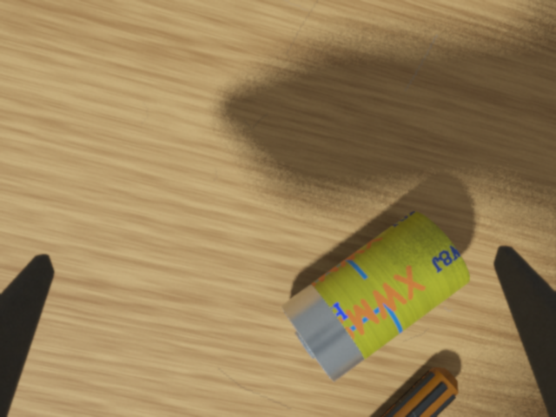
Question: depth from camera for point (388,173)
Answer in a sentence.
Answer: Relative to the camera, point (388,173) sits at a depth of 8.4 inches.

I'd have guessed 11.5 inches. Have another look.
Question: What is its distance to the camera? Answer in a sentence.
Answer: Measured from the camera, point (388,173) is 8.4 inches away.

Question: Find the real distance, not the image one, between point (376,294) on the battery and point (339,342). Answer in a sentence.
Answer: The Euclidean distance from point (376,294) on the battery to point (339,342) measures 0.8 inches.

